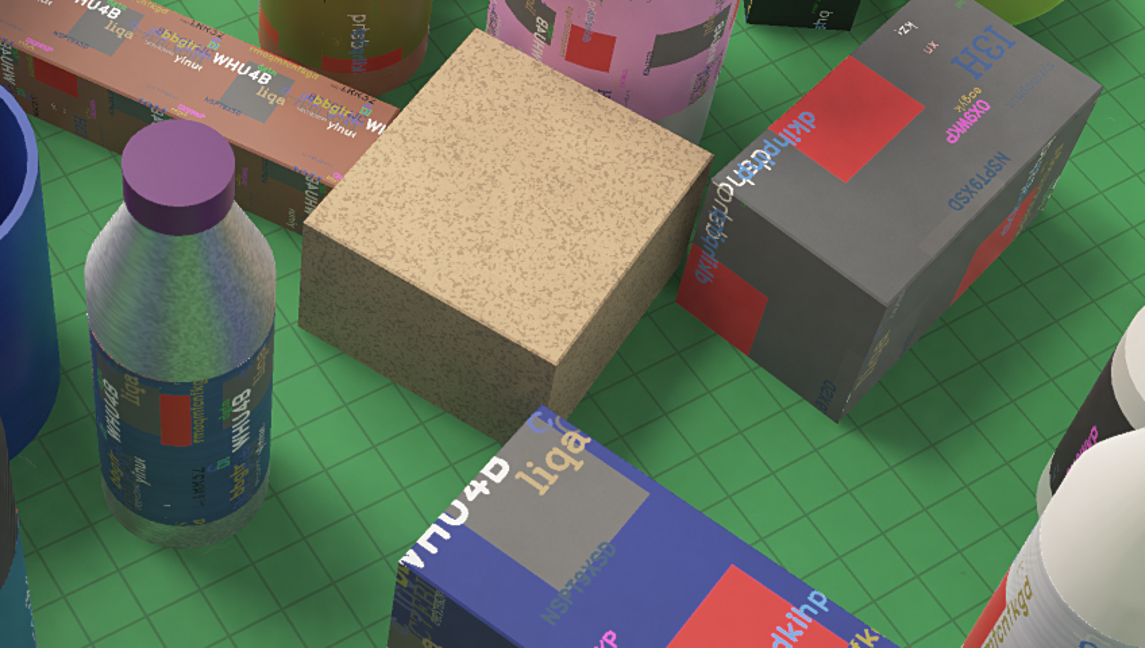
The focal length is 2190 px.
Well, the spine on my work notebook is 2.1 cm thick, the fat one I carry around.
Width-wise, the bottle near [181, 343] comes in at 5 cm.
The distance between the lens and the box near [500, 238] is 72 cm.
